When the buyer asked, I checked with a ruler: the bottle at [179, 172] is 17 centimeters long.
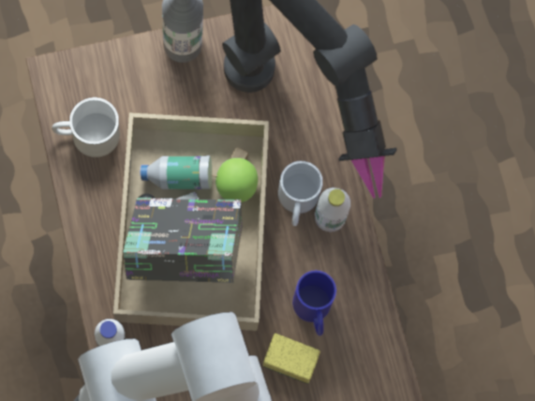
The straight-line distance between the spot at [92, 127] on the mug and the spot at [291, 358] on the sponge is 73 centimeters.
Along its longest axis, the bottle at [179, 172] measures 17 centimeters.
